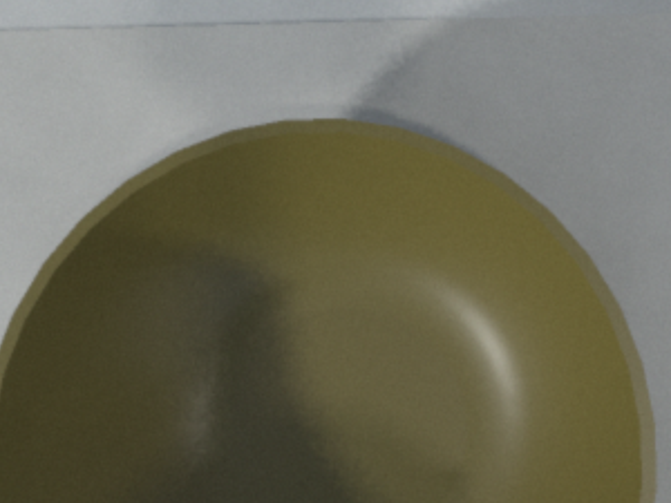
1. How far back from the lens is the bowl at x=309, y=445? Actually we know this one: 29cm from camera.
The distance from the camera to the bowl at x=309, y=445 is 29cm.
